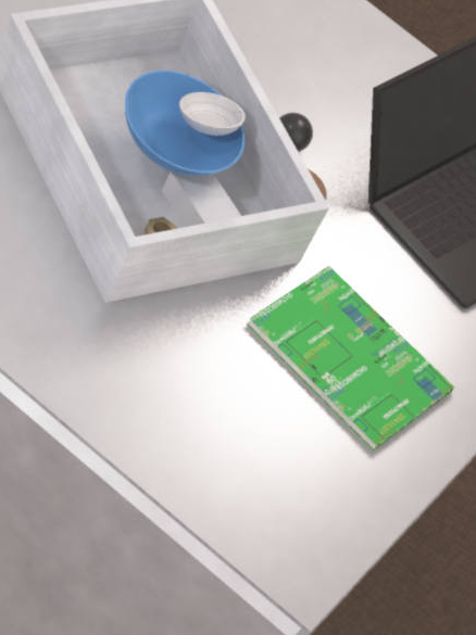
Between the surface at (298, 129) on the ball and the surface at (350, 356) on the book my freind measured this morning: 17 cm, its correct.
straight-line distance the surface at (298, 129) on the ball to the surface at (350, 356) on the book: 17 cm
